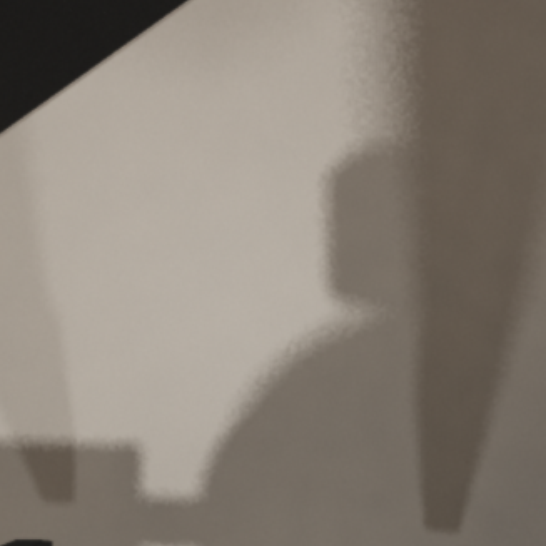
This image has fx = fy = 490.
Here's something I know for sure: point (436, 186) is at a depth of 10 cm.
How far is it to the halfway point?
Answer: 5 cm
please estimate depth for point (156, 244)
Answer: 10.5 cm
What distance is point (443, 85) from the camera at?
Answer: 10.1 cm
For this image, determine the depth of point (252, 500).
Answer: 10.1 cm
